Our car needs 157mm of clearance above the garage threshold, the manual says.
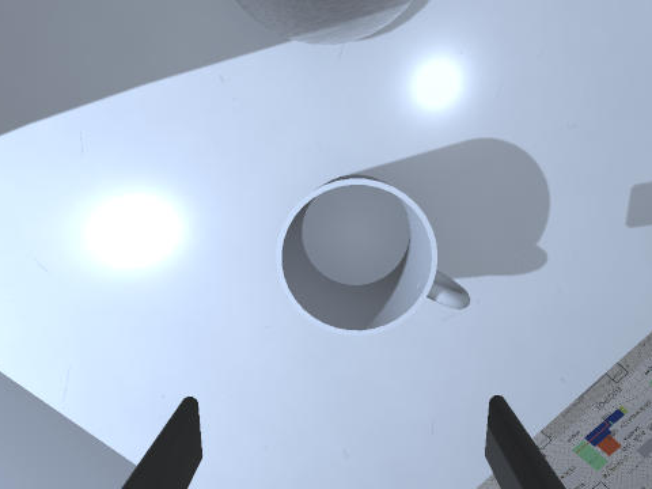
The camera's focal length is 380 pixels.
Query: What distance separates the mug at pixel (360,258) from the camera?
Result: 281mm
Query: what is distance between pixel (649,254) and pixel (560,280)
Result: 68mm
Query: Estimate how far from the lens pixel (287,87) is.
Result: 264mm
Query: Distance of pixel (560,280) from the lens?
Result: 277mm
